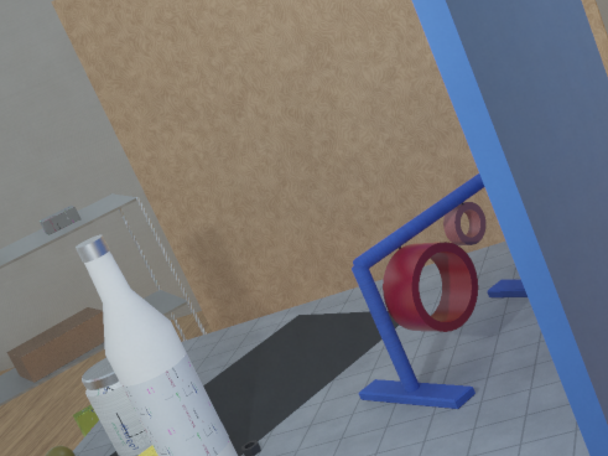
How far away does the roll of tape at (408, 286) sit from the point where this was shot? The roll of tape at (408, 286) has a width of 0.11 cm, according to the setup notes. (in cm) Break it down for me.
0.11 cm can't be right, so I'll go by the picture.
Actual span ≈ 10.6 cm
Edge pixels: (383, 286), (477, 286)
Span in pixels = 477 - 383 = 94 px
Focal length ≈ 1130 px
Distance from the camera = focal length · actual span / span in pixels = 1130 · 10.6 / 94 = 127.4 cm
